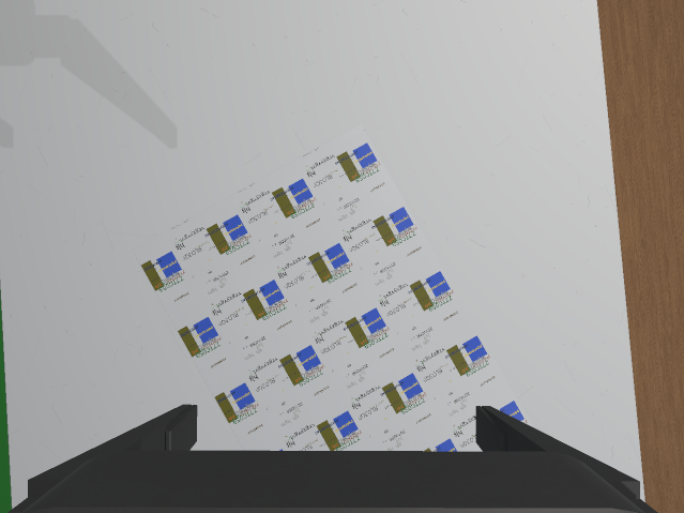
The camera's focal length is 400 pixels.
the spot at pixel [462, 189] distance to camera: 33 cm
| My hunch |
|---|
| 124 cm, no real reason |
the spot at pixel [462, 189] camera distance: 33 cm
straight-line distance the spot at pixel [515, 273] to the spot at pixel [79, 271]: 35 cm
